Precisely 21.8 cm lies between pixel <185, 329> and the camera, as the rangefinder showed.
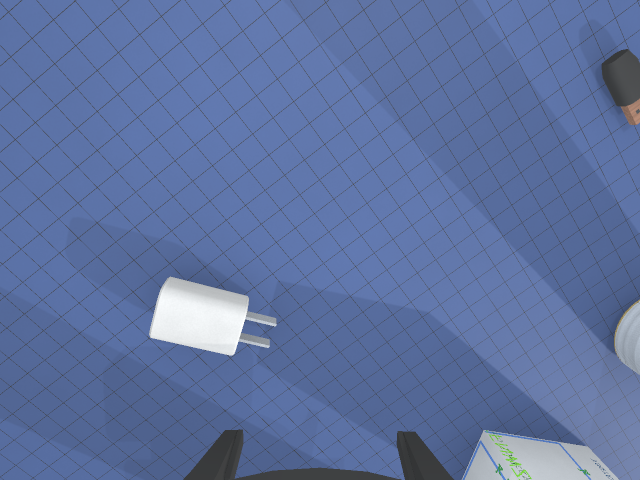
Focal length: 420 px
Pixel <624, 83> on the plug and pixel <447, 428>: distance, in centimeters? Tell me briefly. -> 23.4 cm
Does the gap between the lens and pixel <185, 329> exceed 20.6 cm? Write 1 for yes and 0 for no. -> 1
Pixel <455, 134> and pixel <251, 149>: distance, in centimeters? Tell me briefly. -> It comes to 11.1 cm.
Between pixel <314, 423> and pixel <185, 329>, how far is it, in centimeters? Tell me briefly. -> Straight line: 11.4 cm.
